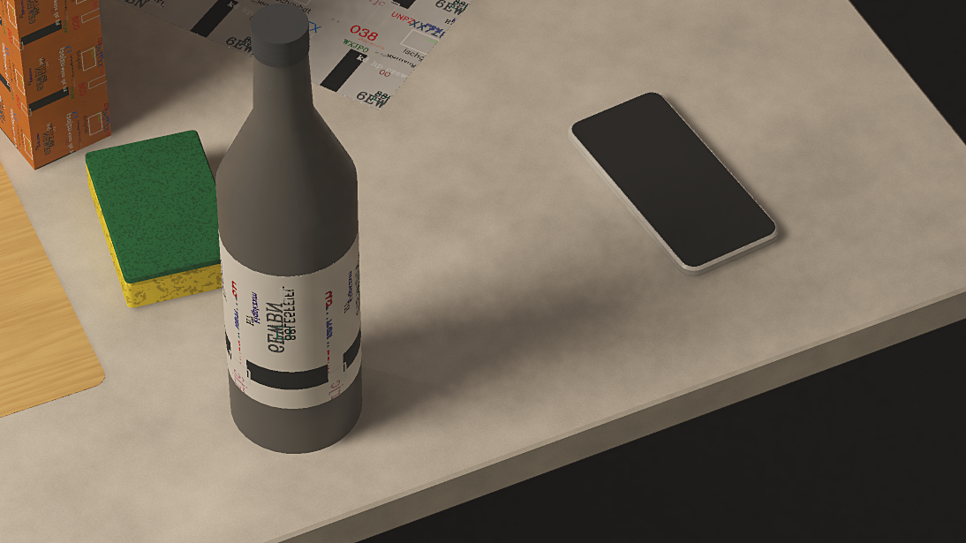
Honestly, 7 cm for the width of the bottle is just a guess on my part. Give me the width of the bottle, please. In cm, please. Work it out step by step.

Distance from the camera ≈ 182.9 cm
Edge pixels: (219, 230), (358, 226)
Size in the image = √((358 - 219)² + (230 - 226)²) = 139 px
Focal length ≈ 3410 px
Physical size = distance from the camera × size in the image / focal length = 182.9 × 139 / 3410 = 7.5 cm
